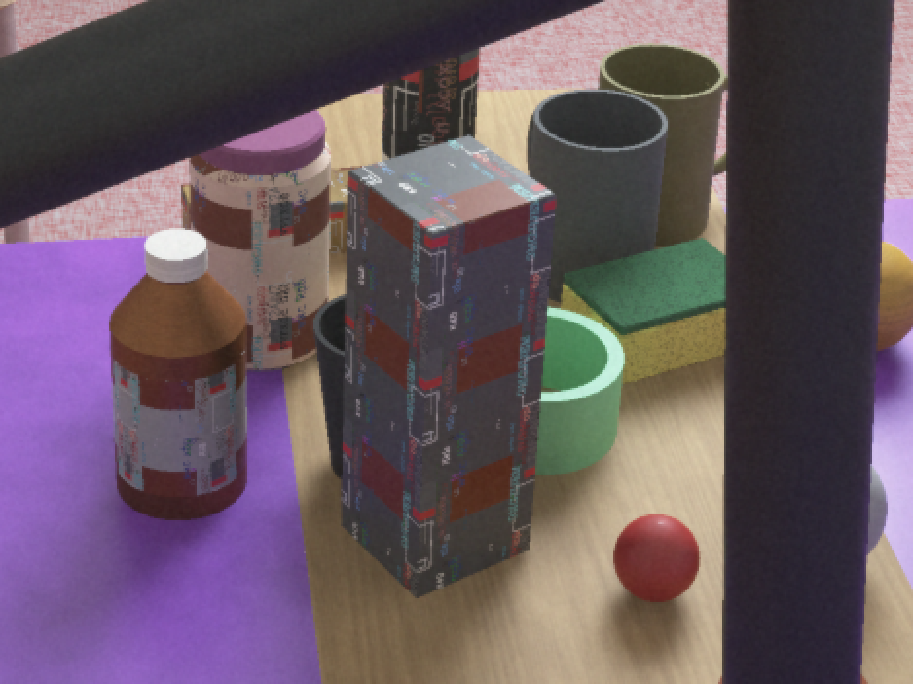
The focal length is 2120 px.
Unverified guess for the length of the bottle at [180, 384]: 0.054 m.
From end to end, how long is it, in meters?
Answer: 0.151 m
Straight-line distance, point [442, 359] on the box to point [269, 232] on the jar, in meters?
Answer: 0.21 m
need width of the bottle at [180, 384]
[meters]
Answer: 0.066 m
